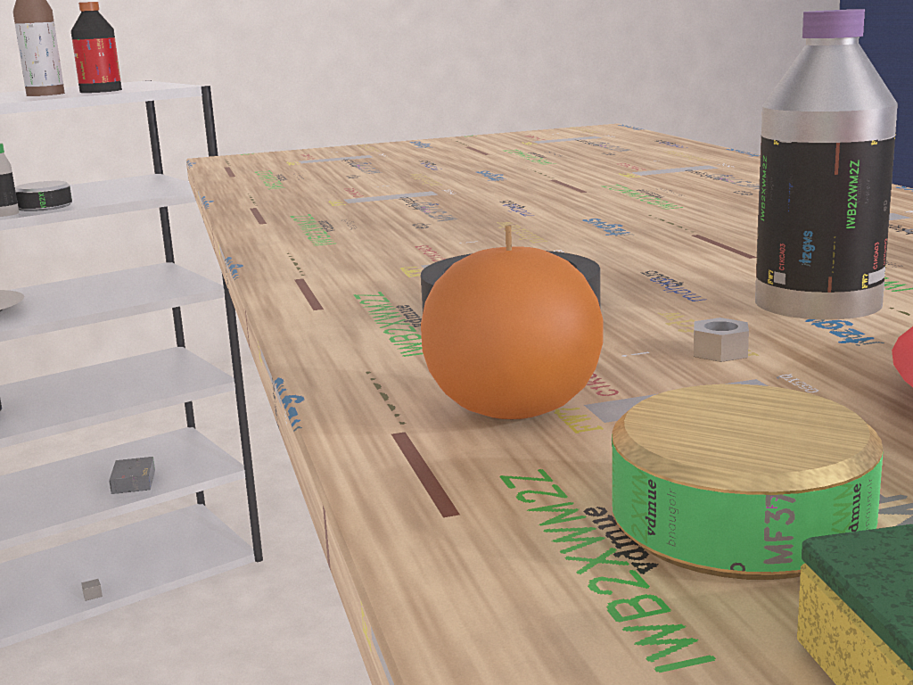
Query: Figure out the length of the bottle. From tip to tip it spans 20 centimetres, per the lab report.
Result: 20 centimetres
